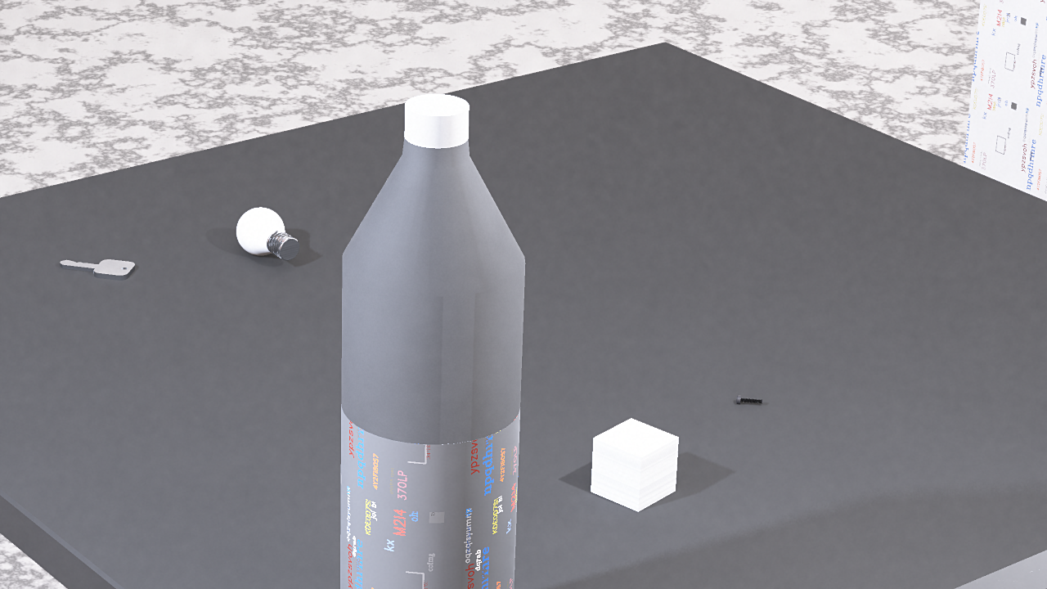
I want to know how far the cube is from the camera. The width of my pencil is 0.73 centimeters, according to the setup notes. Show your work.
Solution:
Actual size: about 4.9 cm
Edges: (592, 462), (676, 467)
Size in pixels = sqrt((676 - 592)^2 + (467 - 462)^2) = 84 px
Focal length: about 2750 px
Depth = focal length * actual size / size in pixels = 2750 * 4.9 / 84 = 160.4 cm
